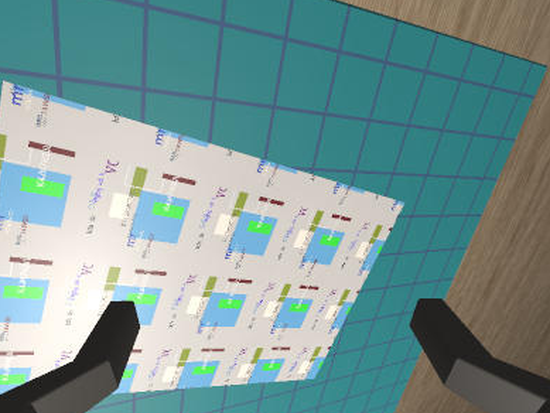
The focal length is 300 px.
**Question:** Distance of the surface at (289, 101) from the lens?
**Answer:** The camera is 19.8 cm from the surface at (289, 101).

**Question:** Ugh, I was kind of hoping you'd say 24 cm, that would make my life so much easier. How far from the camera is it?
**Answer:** Close to 19.8 cm.

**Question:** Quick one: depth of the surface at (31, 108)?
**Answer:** Maybe 13.9 cm.

